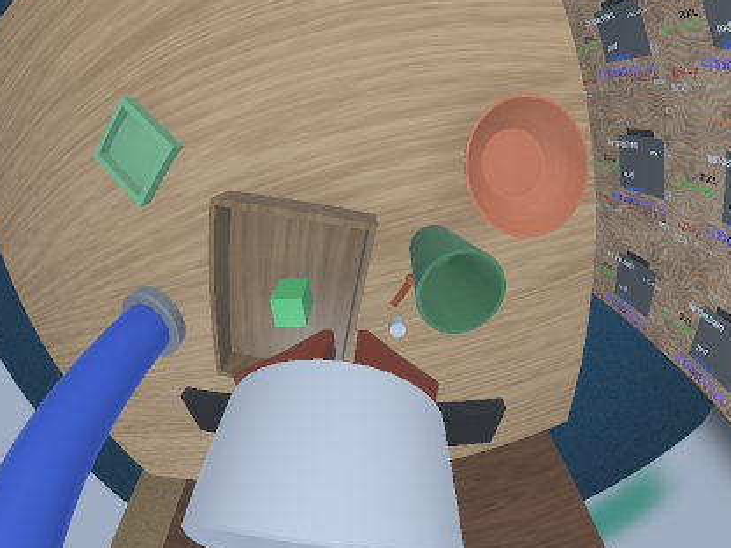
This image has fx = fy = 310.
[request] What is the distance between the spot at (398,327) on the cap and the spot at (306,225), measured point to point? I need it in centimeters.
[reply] Approximately 13.5 centimeters
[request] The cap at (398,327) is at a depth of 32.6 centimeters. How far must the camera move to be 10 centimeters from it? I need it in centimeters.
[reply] 22.6 centimeters
